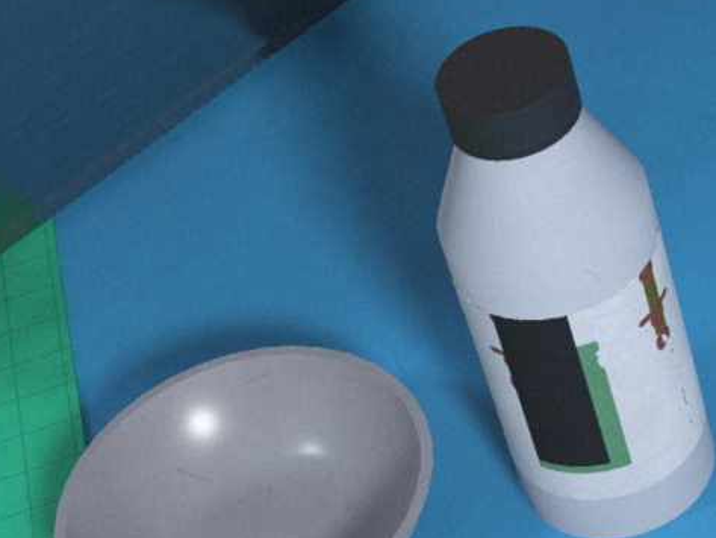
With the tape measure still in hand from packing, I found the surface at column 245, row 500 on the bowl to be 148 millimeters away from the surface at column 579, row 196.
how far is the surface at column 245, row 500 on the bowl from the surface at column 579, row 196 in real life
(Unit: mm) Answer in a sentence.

It comes to 148 millimeters.

